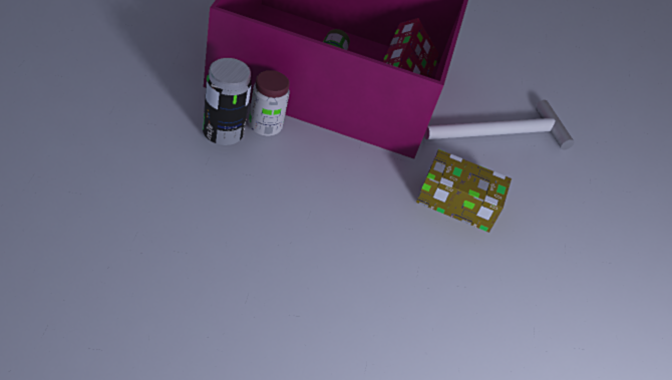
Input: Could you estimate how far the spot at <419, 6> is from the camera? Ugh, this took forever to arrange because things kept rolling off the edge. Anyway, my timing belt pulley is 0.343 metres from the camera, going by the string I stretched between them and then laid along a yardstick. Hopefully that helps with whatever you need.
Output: 1.425 metres.
